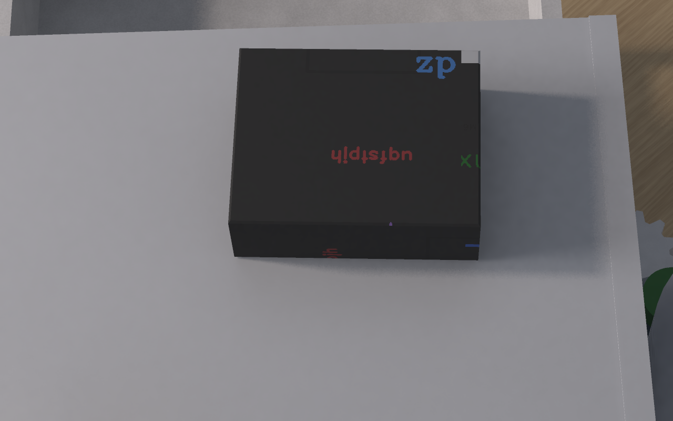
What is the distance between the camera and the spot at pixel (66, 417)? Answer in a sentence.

It's 66.9 cm away.

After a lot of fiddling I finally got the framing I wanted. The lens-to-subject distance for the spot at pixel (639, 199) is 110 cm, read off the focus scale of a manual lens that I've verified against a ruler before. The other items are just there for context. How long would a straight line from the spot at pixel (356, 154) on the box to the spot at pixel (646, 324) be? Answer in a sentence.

It comes to 31.3 cm.

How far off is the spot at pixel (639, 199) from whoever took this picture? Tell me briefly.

110 cm.

